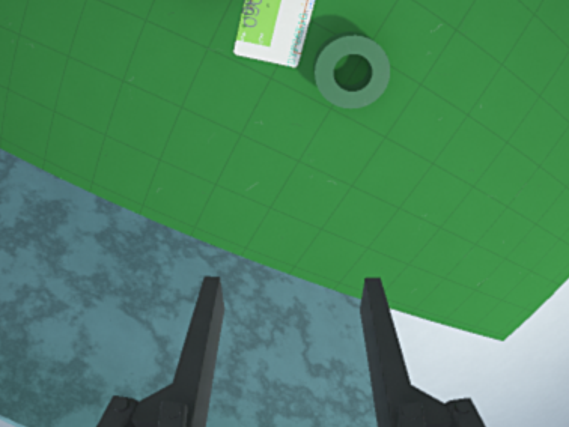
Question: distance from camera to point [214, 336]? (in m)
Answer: About 0.131 m

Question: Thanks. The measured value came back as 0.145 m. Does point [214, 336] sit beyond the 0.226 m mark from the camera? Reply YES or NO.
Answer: NO

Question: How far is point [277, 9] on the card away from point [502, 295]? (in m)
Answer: About 0.504 m

